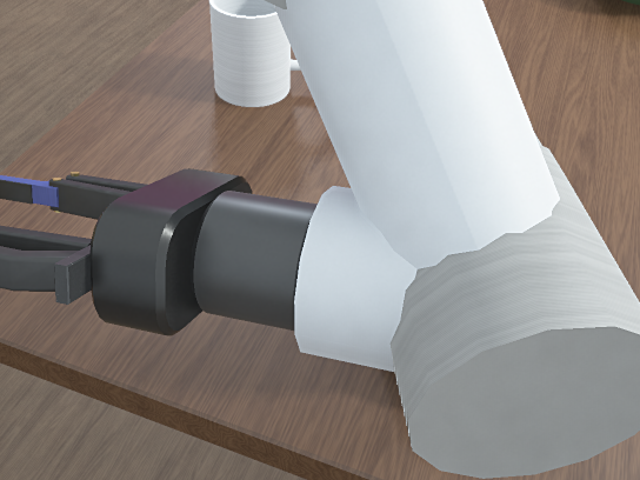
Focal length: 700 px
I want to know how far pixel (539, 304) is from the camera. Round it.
21 cm.
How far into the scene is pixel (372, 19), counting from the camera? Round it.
22 cm.
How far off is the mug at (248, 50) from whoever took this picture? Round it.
60 cm.
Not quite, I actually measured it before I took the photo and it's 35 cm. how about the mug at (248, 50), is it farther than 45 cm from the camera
Nope.
